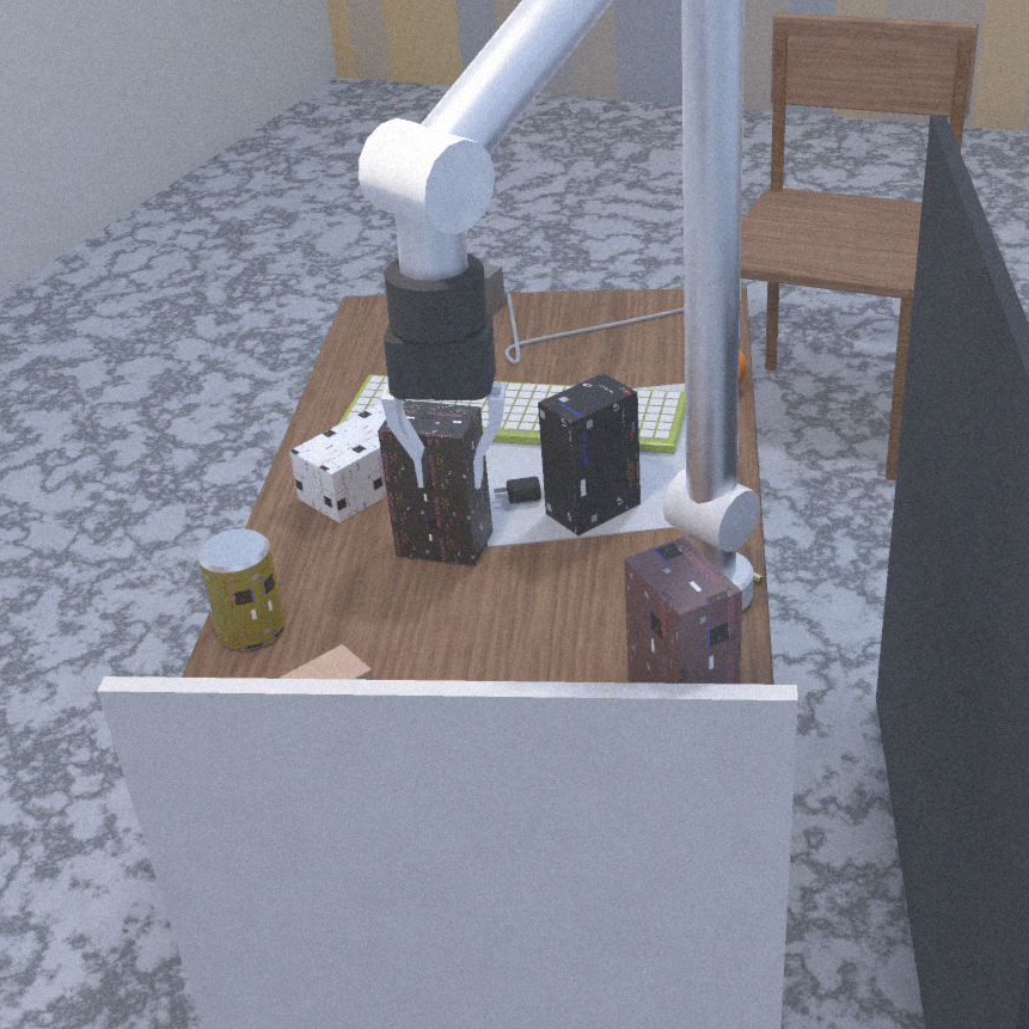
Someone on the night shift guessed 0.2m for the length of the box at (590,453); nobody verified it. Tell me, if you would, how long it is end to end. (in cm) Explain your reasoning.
Distance from the camera ≈ 164.0 cm
Edges: (586, 380), (596, 526)
Size in pixels = sqrt((596 - 586)^2 + (526 - 380)^2) = 146 px
Focal length ≈ 1460 px
True size = distance from the camera * size in pixels / focal length = 164.0 * 146 / 1460 = 16.4 cm
